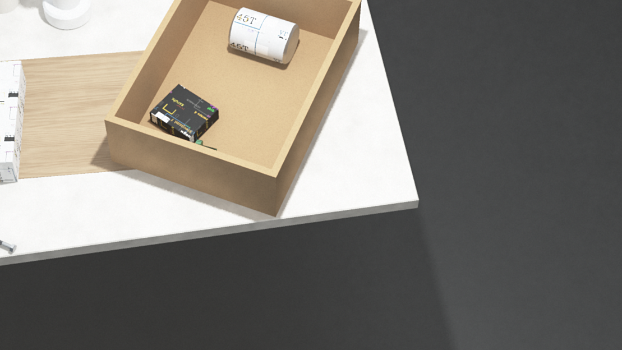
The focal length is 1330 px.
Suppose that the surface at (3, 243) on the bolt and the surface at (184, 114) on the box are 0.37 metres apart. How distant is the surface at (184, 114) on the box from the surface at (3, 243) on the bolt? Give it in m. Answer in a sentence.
The 3D distance between the surface at (3, 243) on the bolt and the surface at (184, 114) on the box comes to 0.37 metres.
